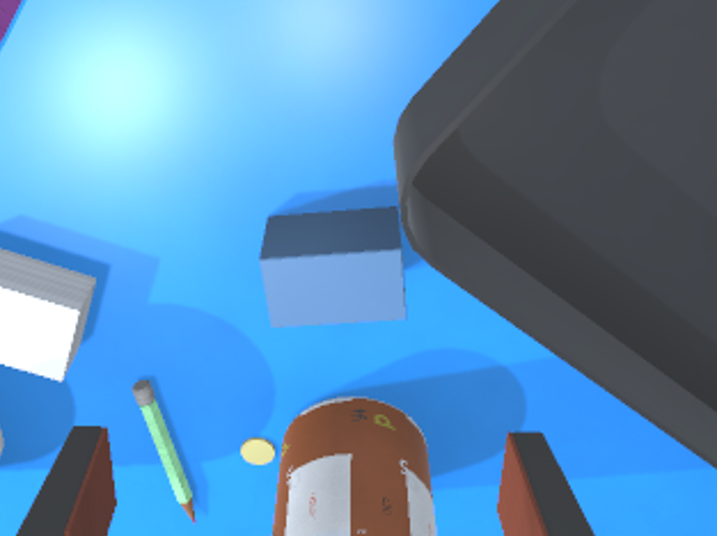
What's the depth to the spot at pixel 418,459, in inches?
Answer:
Roughly 14.6 in
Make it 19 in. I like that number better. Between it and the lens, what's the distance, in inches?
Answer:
Roughly 14.6 in
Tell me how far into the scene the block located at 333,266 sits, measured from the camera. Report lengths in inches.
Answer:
Roughly 11.9 in
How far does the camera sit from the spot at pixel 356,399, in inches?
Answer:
Roughly 15 in
